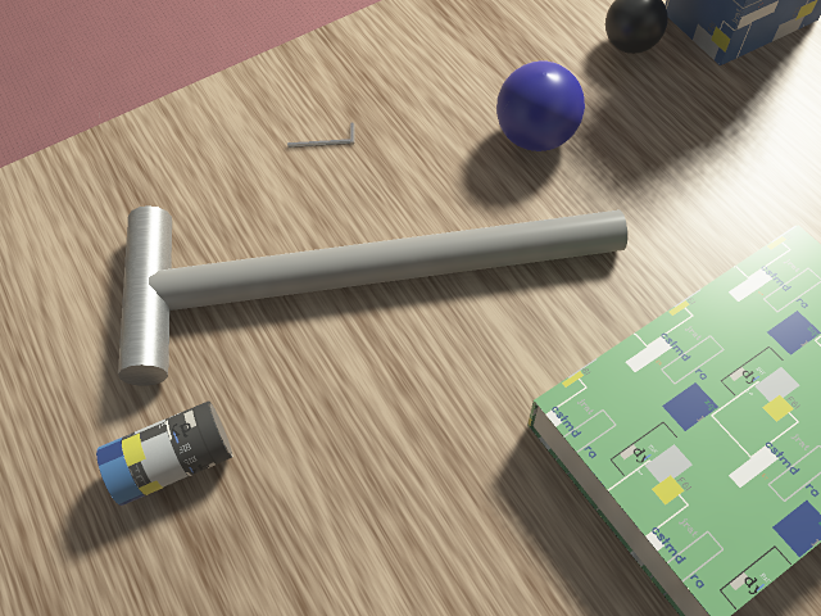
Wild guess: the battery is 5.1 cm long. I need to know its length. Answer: 6.3 cm
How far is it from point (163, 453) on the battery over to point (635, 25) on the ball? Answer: 41.2 cm
